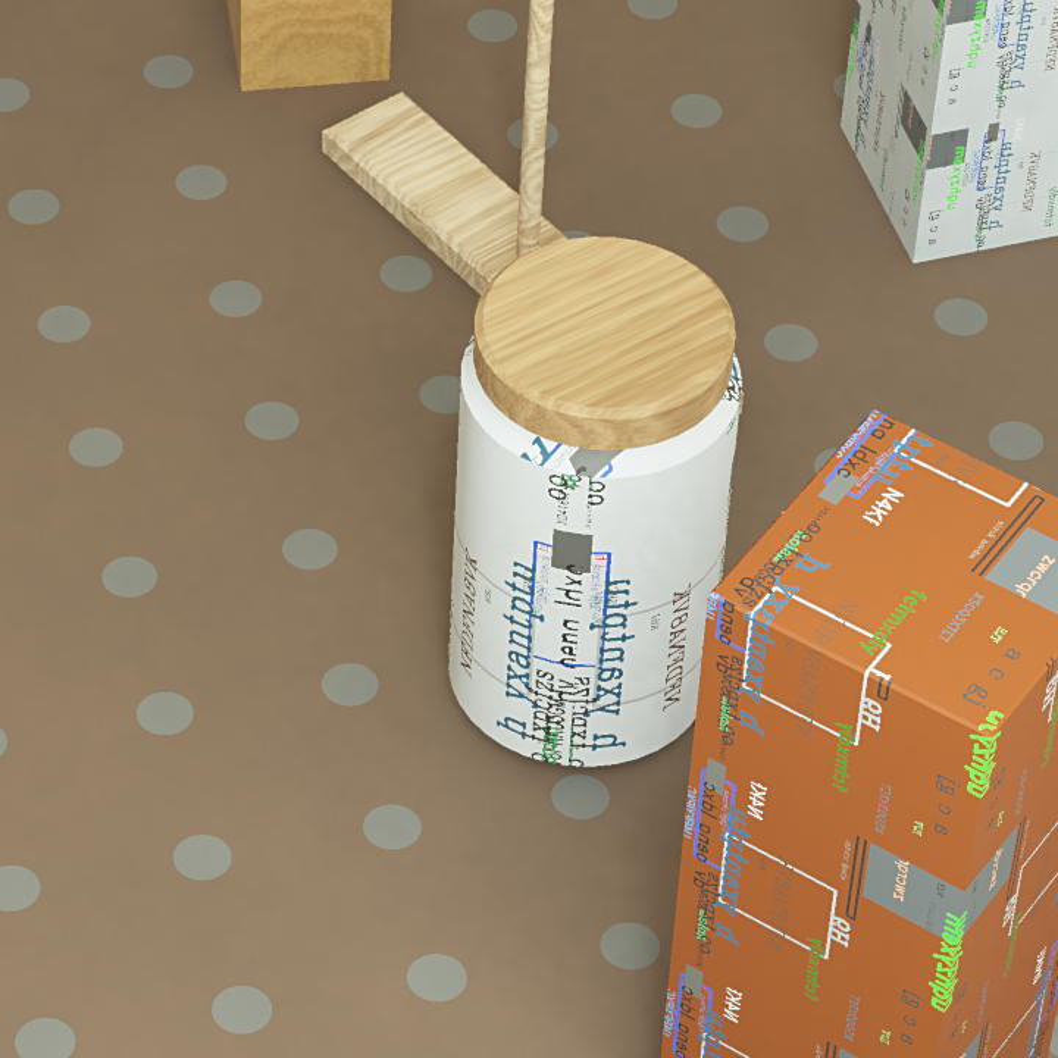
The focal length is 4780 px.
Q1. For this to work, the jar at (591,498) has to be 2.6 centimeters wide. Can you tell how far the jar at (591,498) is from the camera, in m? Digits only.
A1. 1.198

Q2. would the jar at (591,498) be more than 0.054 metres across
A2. yep

